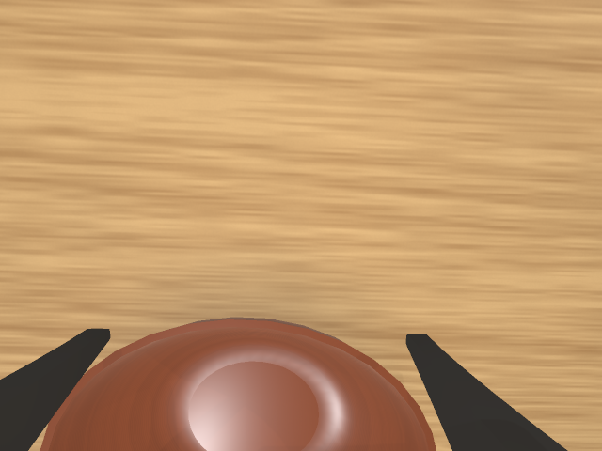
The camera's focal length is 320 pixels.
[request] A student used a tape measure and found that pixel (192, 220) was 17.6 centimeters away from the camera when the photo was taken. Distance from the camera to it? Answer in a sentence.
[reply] That's 17.6 centimeters.
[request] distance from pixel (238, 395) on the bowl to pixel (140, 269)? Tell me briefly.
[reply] Straight line: 9.8 centimeters.
